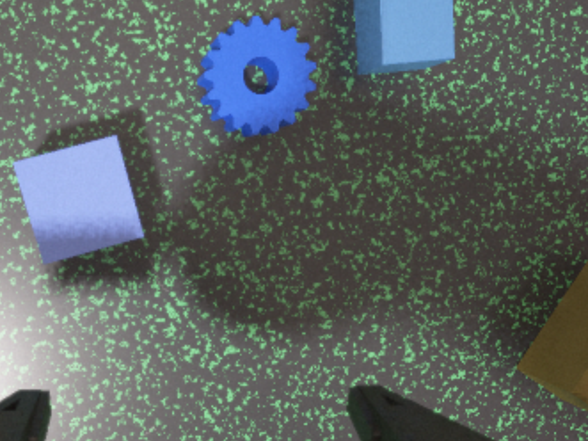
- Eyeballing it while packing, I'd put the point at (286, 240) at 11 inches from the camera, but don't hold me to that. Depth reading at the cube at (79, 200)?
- Around 6.6 inches
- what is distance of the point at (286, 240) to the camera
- Around 8.6 inches
